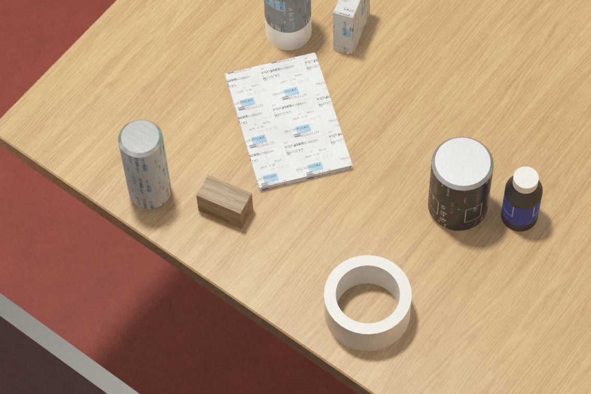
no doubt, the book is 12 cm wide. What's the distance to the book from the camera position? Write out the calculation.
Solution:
Real size = 12.0 cm (your figure)
Opposite edges: (242, 134), (333, 107)
Size in pixels = √((333 - 242)² + (134 - 107)²) = 95 px
Focal length ≈ 1830 px
Depth = focal length · real size / size in pixels = 1830 · 12.0 / 95 = 231.2 cm
